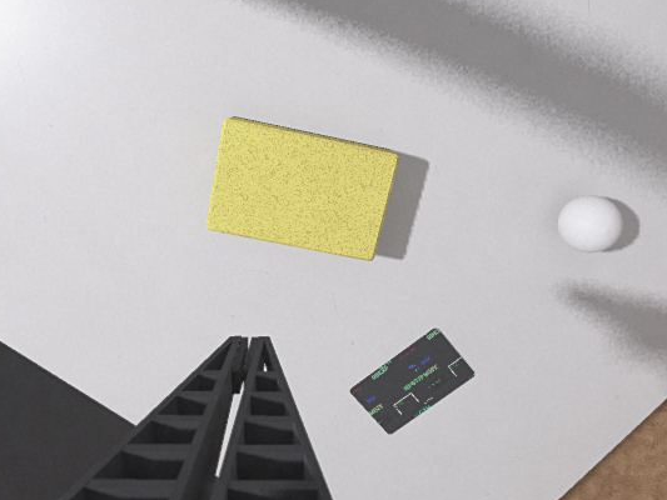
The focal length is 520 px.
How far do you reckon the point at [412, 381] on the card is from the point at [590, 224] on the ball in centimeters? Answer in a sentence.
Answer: That's roughly 17.5 centimetres.
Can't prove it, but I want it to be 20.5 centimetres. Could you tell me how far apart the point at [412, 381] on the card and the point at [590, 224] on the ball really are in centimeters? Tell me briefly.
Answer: 17.5 centimetres or so.
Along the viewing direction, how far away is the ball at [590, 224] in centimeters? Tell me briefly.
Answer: 34.5 centimetres.
